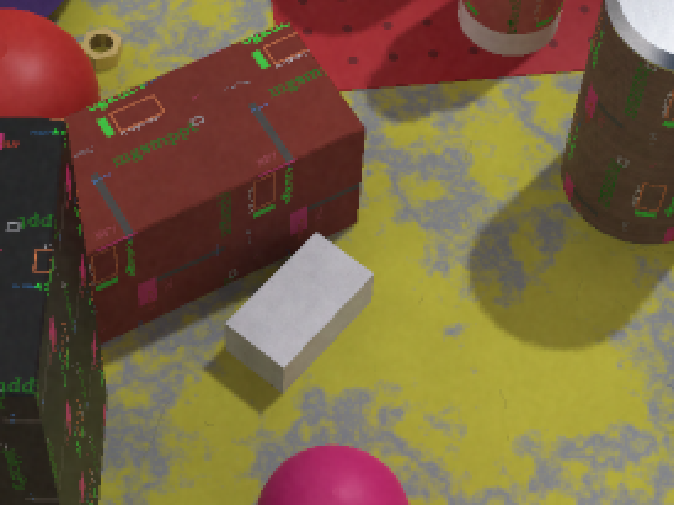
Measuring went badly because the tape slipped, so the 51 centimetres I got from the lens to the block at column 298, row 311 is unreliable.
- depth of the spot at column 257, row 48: 69 centimetres
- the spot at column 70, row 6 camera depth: 79 centimetres
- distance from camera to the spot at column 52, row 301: 51 centimetres
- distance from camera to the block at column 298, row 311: 69 centimetres
